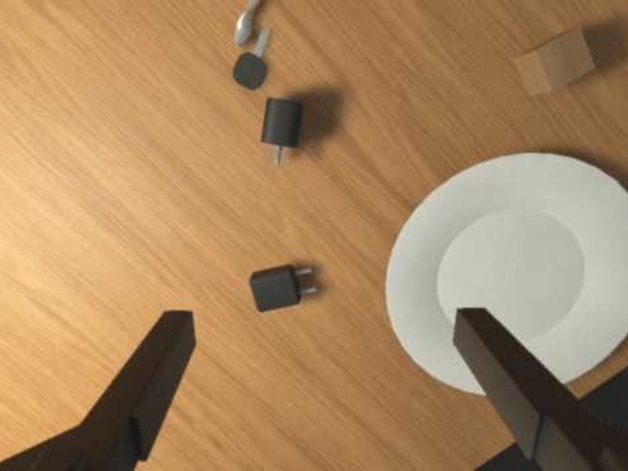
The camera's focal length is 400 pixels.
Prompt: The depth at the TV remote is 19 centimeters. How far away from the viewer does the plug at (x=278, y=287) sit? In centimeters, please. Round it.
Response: 36 centimeters.

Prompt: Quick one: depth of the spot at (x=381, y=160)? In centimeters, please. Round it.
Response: 35 centimeters.

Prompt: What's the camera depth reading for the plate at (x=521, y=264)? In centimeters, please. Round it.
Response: 37 centimeters.

